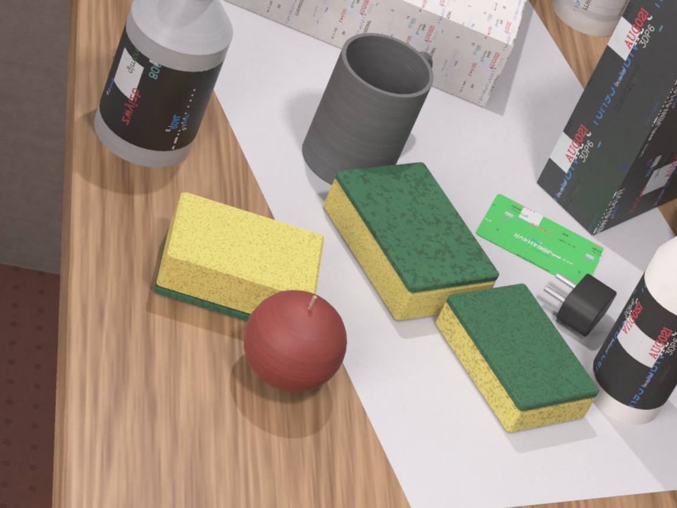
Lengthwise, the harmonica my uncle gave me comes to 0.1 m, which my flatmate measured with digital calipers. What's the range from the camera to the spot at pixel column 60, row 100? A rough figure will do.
2.3 m.

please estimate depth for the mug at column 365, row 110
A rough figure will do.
1.5 m.

